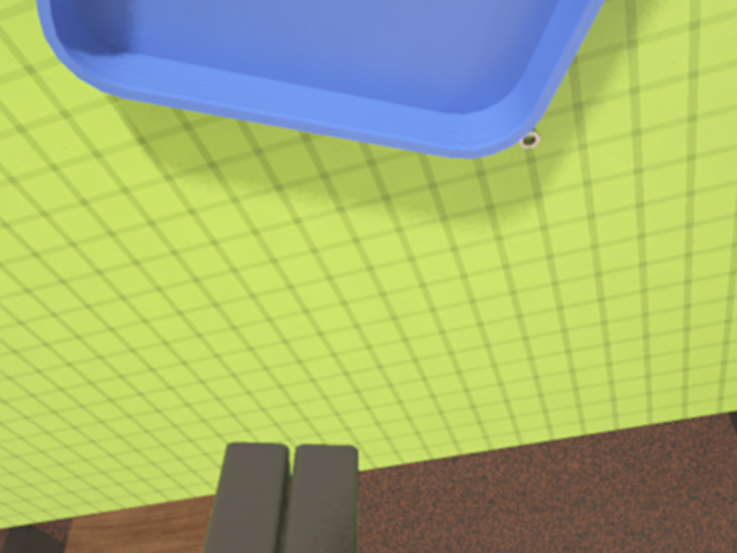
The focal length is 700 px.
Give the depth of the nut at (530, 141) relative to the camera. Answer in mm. The nut at (530, 141) is at a depth of 349 millimeters.
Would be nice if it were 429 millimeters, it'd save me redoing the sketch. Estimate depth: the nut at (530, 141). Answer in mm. The nut at (530, 141) is at a depth of 349 millimeters.
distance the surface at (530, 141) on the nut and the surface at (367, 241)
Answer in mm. Measured point to point, the surface at (530, 141) on the nut and the surface at (367, 241) are 109 millimeters apart.
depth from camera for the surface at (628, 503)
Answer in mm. The distance between the lens and the surface at (628, 503) is 2210 millimeters.
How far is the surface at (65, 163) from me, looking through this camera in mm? The surface at (65, 163) has a depth from the camera of 354 millimeters.
